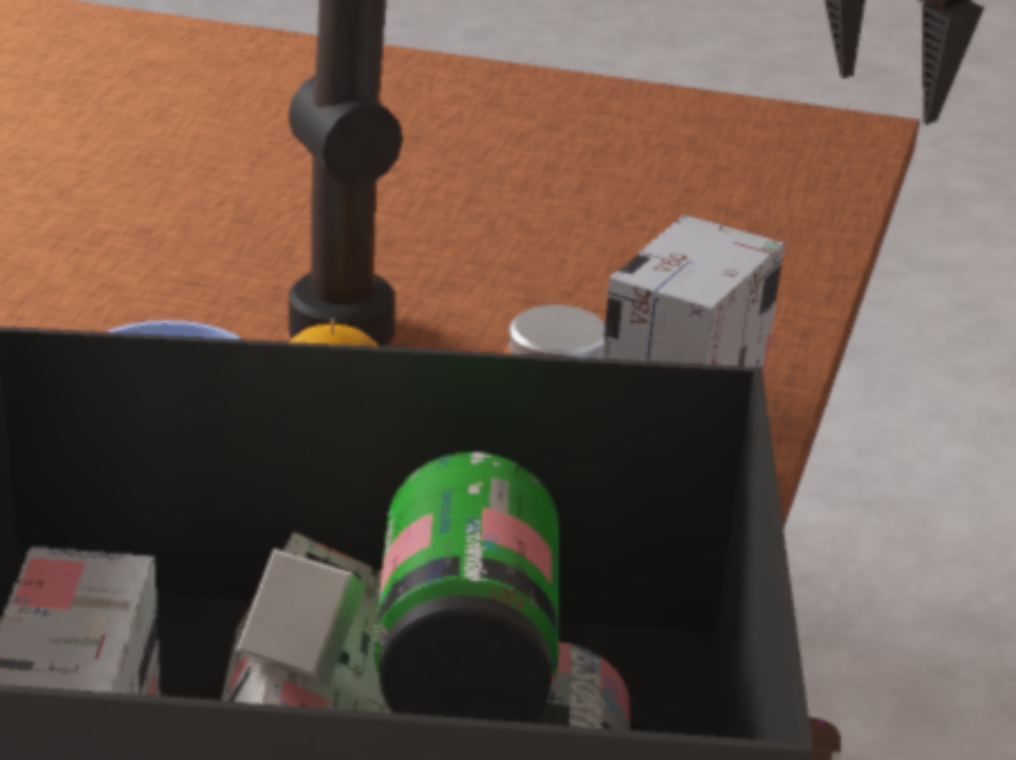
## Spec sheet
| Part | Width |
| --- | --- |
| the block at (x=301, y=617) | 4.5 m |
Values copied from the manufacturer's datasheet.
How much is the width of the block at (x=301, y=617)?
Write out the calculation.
4.5 m can't be right, so I'll go by the picture.
Distance ~ 101.1 cm
Endpoints: (257, 601), (345, 633)
Size in pixels = sqrt((345 - 257)**2 + (633 - 601)**2) = 94 px
Focal length ~ 2150 px
Real size = distance * size in pixels / focal length = 101.1 * 94 / 2150 = 4.4 cm
